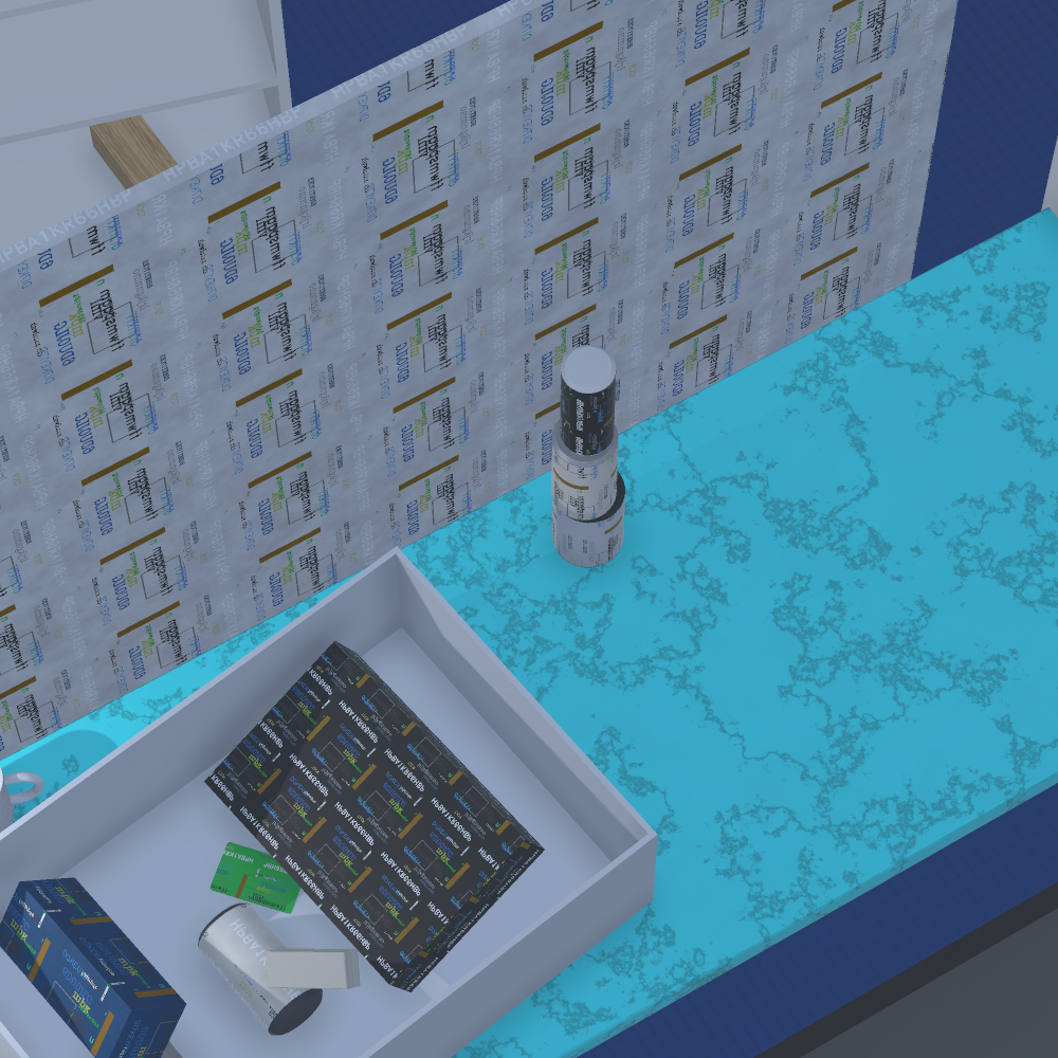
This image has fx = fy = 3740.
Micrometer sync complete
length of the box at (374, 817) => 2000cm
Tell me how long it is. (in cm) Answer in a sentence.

About 30cm, going by the photo. Is 2000cm a typo?

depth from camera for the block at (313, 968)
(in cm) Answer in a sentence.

Its depth is about 356cm.

